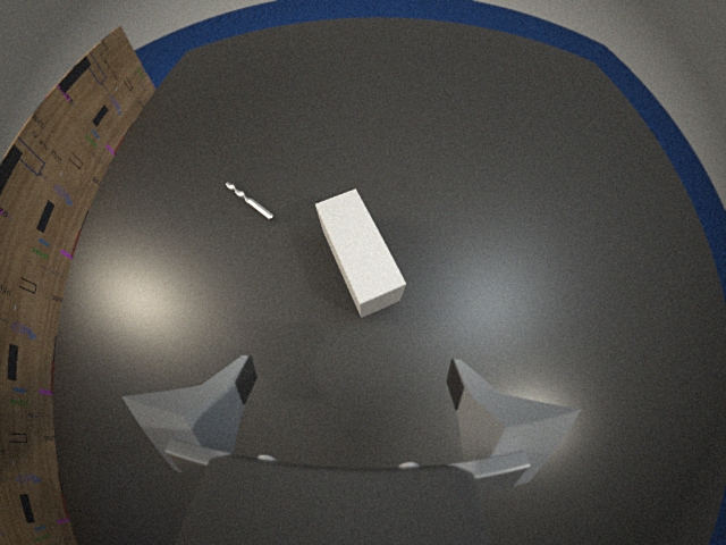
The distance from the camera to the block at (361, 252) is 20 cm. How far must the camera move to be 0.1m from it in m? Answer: It works out to 0.1m.
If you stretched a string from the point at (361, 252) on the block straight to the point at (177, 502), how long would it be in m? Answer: Straight line: 0.294m.
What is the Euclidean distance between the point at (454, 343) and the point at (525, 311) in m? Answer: It comes to 0.076m.
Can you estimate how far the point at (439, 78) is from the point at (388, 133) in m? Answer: Straight line: 0.166m.
